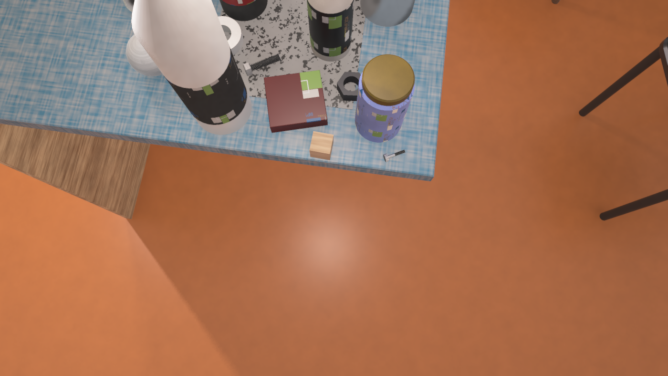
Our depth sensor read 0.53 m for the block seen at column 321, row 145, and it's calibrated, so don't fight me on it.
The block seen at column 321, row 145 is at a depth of 0.53 m.
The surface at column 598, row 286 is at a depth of 1.208 m.
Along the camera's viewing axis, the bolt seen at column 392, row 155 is 0.545 m out.
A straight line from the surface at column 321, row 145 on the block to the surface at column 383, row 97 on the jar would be 0.109 m long.
